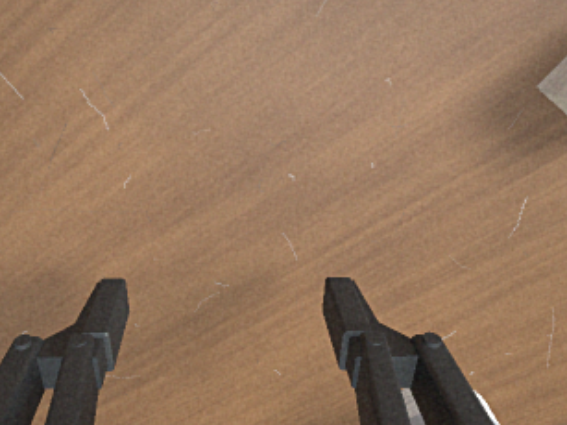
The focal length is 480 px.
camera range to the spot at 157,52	149 millimetres
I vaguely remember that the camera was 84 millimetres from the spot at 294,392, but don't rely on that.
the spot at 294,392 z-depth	219 millimetres
